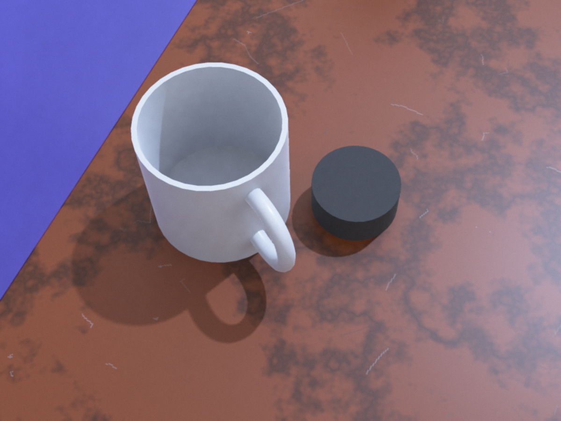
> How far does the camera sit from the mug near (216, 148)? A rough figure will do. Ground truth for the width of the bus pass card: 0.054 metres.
0.54 metres
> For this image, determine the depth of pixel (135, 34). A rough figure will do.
1.03 metres
